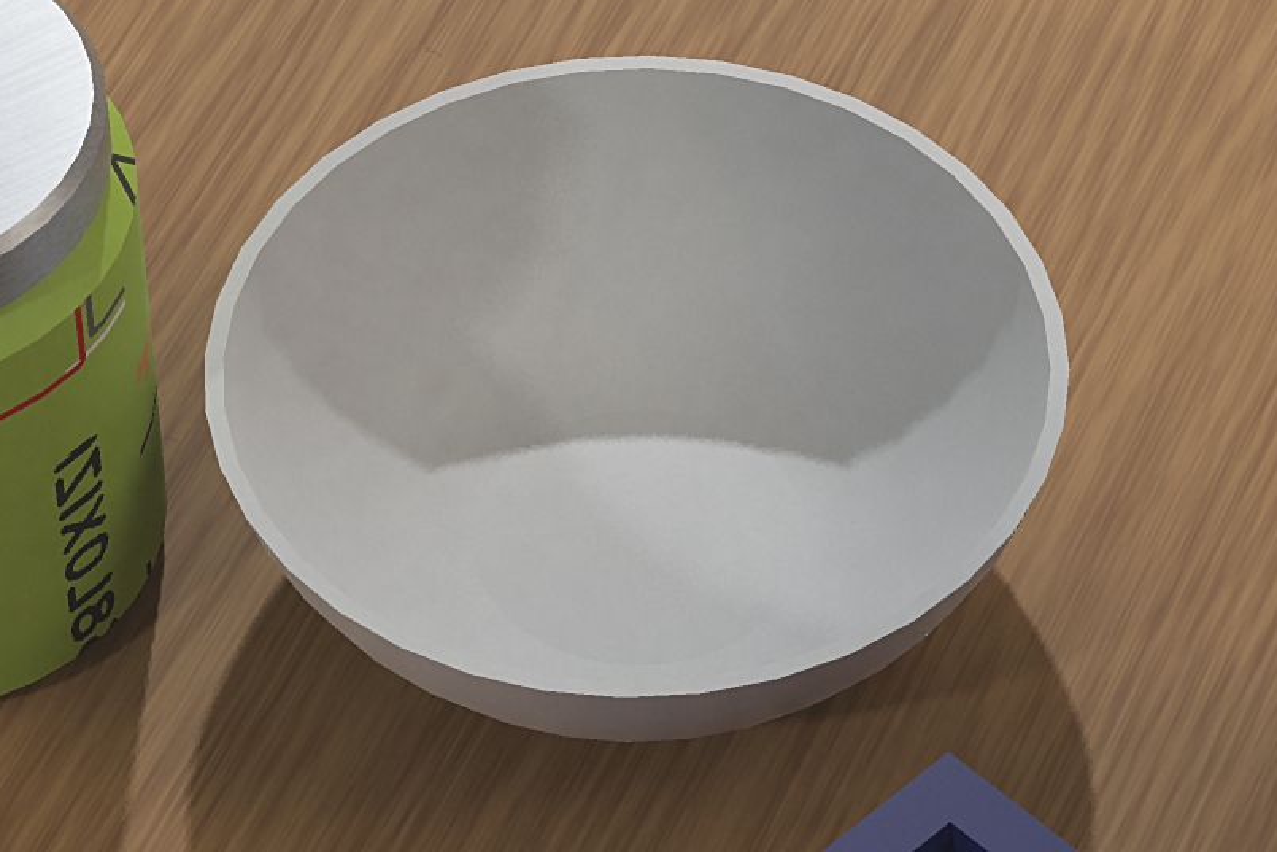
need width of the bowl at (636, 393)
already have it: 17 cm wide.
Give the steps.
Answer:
Real size ≈ 17.0 cm, as given
No estimate is needed, so the answer is 17.0 cm.
